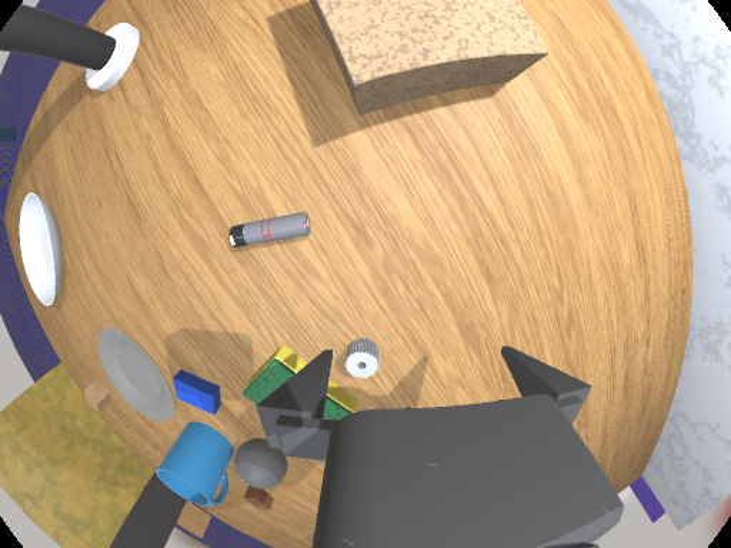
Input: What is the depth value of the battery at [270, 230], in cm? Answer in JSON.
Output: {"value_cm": 19.6}
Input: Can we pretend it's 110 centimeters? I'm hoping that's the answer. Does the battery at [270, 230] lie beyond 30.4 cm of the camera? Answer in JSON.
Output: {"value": false}
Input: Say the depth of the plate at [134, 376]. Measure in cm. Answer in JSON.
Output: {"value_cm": 27}
